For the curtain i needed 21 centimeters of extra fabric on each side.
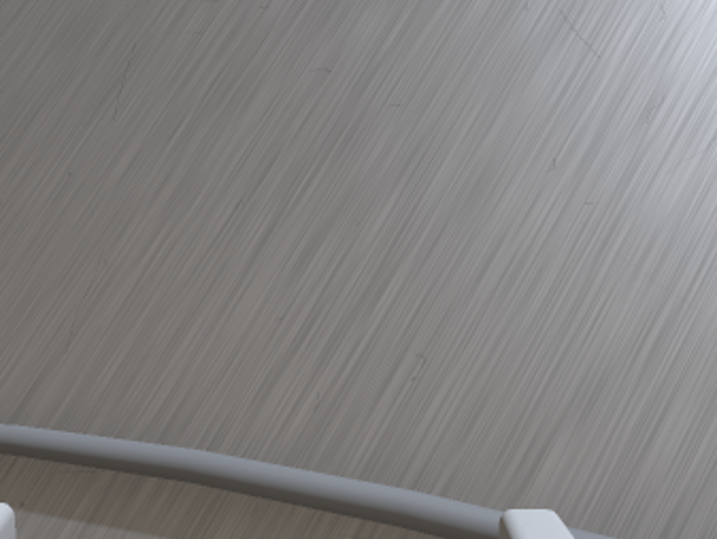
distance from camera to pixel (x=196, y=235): 17 centimeters
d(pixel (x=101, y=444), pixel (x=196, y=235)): 5 centimeters
